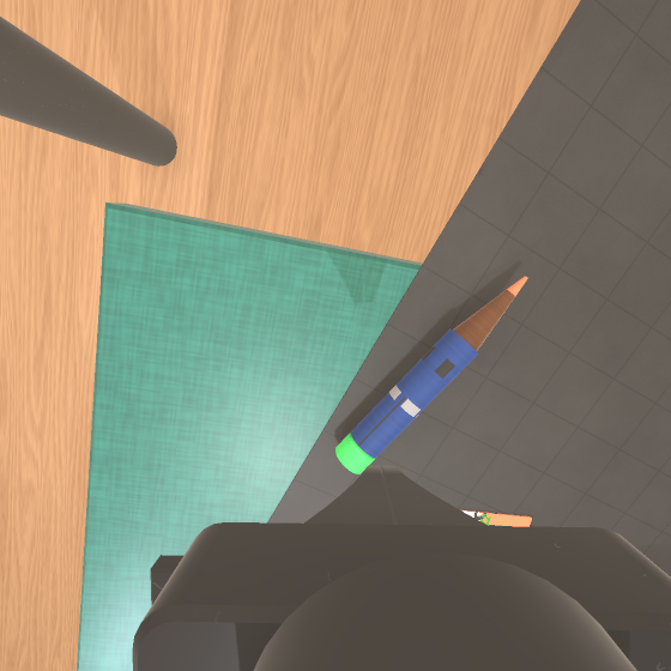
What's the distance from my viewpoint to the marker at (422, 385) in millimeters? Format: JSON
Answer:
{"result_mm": 207}
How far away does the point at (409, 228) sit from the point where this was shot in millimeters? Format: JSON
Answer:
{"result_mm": 1096}
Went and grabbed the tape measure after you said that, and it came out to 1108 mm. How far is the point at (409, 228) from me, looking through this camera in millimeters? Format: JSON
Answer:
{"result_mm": 1108}
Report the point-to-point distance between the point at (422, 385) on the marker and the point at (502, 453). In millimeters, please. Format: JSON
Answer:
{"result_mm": 78}
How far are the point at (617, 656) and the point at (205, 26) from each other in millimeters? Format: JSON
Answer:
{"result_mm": 1182}
